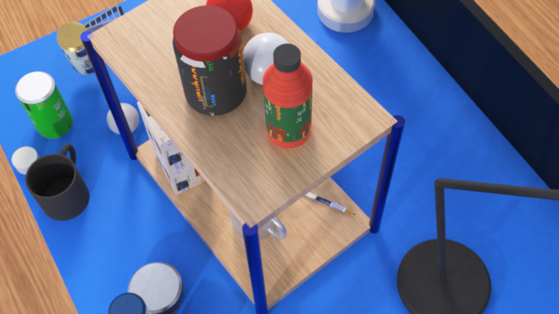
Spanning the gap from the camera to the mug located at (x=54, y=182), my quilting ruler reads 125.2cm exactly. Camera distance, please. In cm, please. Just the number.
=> 125.2
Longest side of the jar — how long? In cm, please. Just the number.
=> 14
